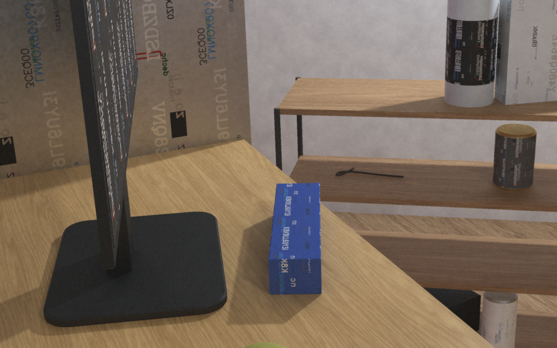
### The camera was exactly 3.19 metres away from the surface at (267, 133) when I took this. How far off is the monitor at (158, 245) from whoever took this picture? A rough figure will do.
0.91 metres

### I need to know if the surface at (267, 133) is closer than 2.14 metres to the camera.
no

